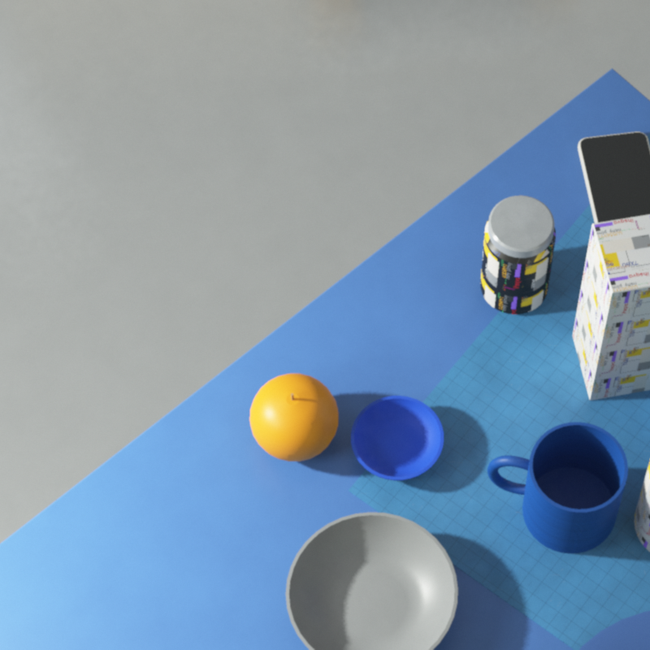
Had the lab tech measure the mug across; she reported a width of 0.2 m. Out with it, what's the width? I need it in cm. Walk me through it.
True size = 20.0 cm (given)
So the width is 20.0 cm.
